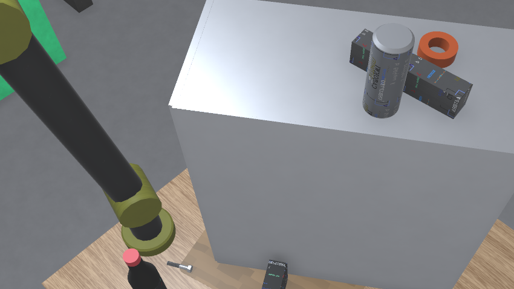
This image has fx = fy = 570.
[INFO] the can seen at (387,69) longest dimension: 14 cm
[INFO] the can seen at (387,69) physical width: 5 cm
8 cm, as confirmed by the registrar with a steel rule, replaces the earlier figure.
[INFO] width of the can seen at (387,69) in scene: 8 cm
